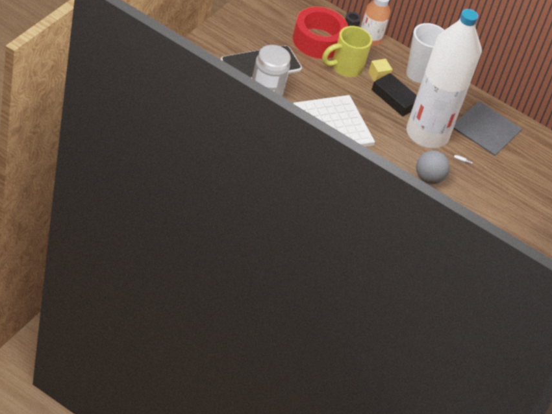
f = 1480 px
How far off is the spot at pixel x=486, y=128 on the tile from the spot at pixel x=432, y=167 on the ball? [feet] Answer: 0.8
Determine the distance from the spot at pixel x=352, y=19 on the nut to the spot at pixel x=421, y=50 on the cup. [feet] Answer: 0.7
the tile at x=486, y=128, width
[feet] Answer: 0.3
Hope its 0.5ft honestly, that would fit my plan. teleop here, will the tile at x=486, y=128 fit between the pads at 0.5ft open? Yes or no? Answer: yes
